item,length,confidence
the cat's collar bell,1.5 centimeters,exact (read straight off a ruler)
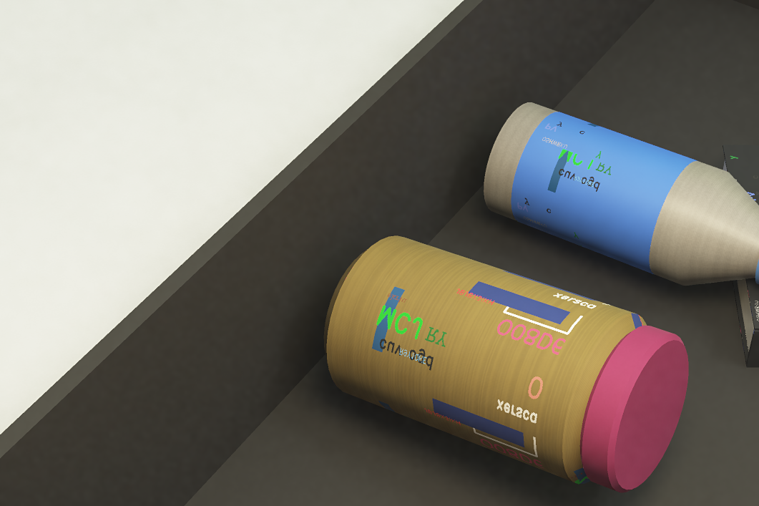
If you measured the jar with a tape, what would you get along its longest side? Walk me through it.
Depth ≈ 67.3 cm
Opposite edges: (329, 306), (677, 422)
Size in pixels = sqrt((677 - 329)^2 + (422 - 306)^2) = 367 px
Focal length ≈ 1650 px
Actual size = depth * size in pixels / focal length = 67.3 * 367 / 1650 = 15.0 cm
